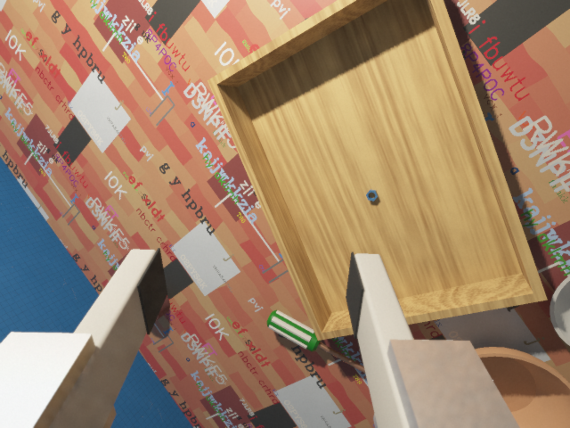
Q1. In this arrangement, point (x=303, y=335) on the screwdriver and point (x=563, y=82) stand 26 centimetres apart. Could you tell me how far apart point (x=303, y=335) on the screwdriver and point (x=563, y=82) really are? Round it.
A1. 26 centimetres

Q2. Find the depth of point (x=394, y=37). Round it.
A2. about 25 centimetres

